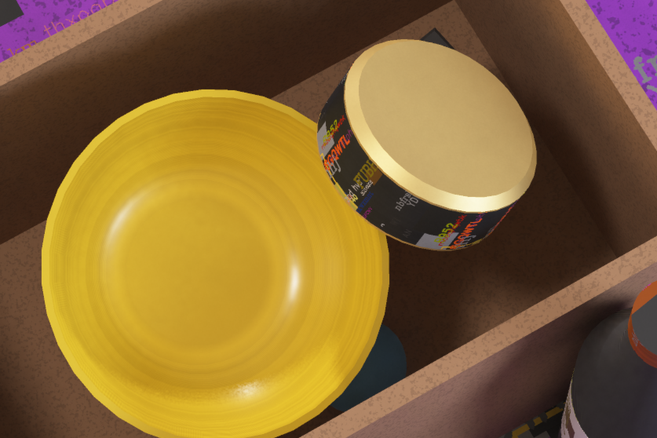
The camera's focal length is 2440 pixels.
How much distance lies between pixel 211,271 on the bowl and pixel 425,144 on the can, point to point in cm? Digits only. 11
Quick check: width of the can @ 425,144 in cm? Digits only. 8
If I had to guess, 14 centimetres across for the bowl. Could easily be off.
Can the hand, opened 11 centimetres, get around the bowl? no
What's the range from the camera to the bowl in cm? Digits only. 99
